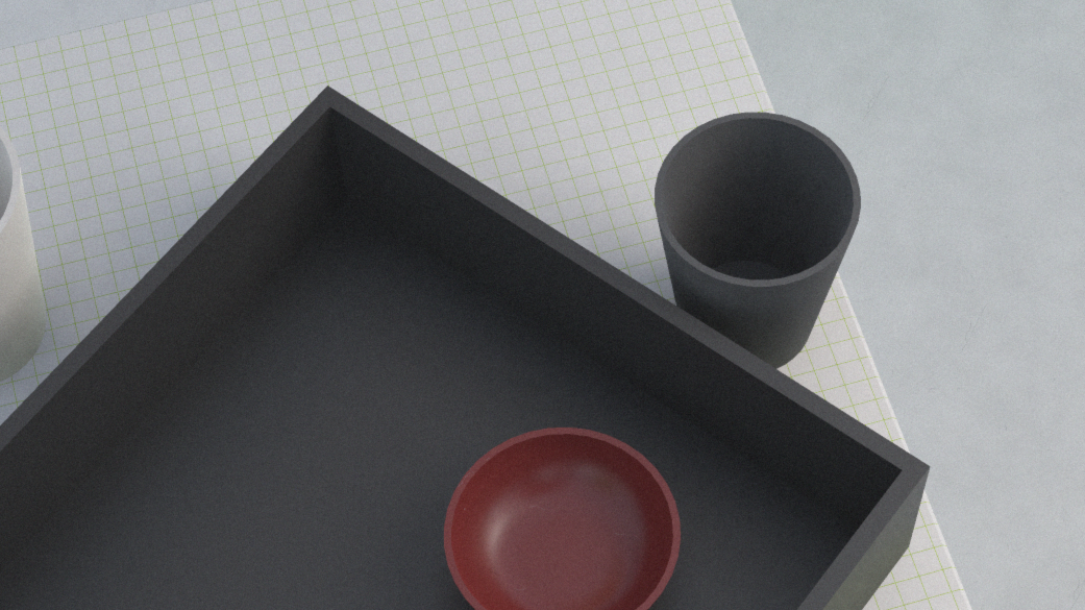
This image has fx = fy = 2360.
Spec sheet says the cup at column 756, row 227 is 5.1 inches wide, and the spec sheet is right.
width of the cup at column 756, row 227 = 5.1 inches
